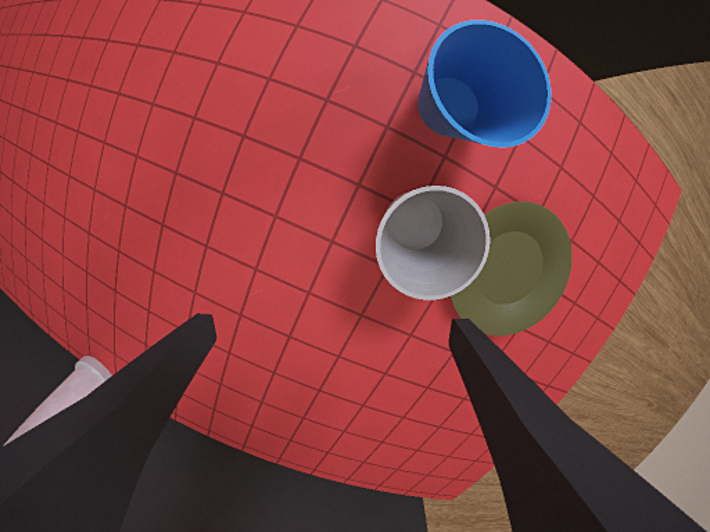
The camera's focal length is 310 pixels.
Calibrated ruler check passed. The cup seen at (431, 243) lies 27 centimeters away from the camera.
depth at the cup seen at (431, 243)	27 centimeters.
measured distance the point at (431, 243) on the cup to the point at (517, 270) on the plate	10 centimeters.
